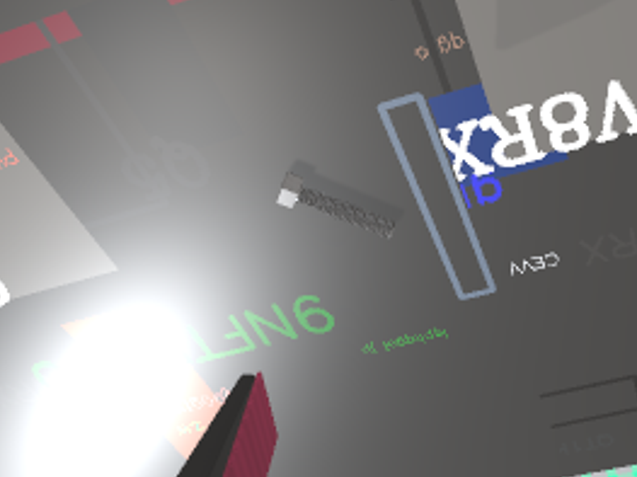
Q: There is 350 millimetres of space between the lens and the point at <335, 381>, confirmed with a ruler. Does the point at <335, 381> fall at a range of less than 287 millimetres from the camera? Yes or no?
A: no
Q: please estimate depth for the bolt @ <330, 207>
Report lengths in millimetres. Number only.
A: 276
